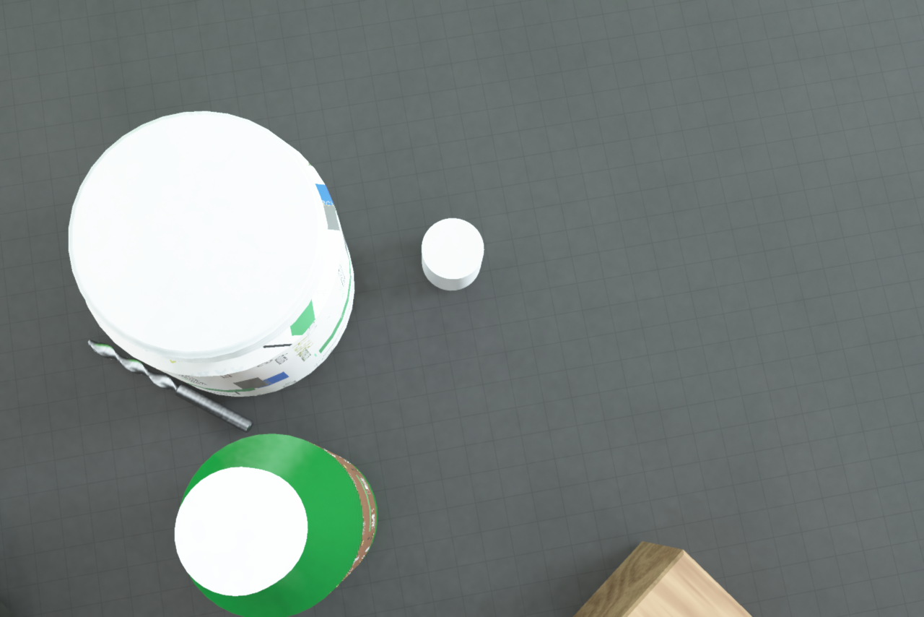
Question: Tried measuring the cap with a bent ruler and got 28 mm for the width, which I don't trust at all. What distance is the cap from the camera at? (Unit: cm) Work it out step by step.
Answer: True span ≈ 2.4 cm
Opposite edges: (421, 254), (482, 254)
Apparent span = 482 − 421 = 61 px
Focal length ≈ 1050 px
Distance from the camera = focal length × true span ÷ apparent span = 1050 × 2.4 ÷ 61 = 41.3 cm
